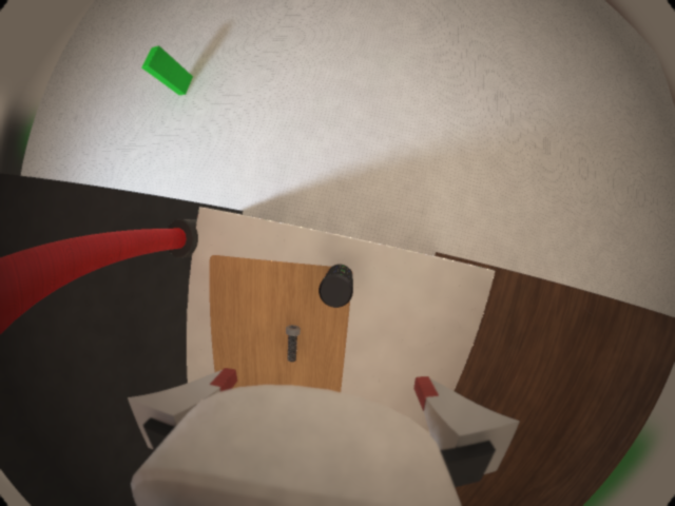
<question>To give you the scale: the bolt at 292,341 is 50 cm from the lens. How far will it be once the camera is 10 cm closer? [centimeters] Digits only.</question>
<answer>40</answer>
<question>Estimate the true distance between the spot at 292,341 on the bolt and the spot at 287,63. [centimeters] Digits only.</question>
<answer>144.6</answer>
